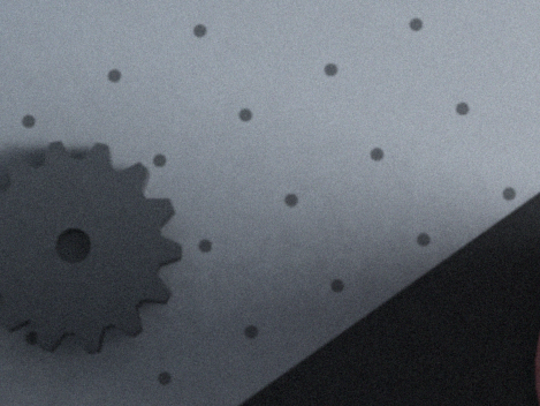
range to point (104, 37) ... 58.4 cm.
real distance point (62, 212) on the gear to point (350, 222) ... 6.7 cm.
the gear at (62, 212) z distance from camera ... 57.1 cm.
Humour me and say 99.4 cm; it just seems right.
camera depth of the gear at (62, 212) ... 57.1 cm.
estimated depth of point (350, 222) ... 57.8 cm.
